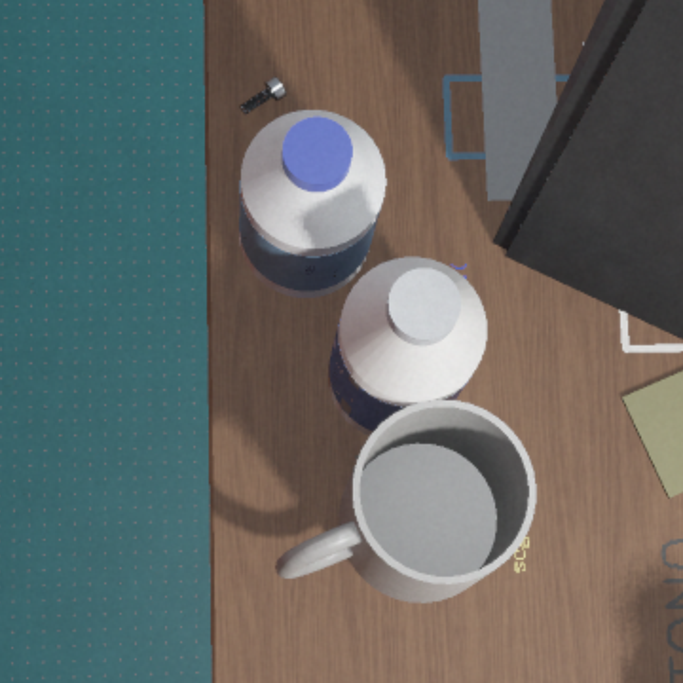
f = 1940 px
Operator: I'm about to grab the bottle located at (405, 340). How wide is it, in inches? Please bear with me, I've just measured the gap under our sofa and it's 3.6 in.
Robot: 2.4 in
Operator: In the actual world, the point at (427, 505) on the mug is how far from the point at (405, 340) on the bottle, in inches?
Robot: 6 in
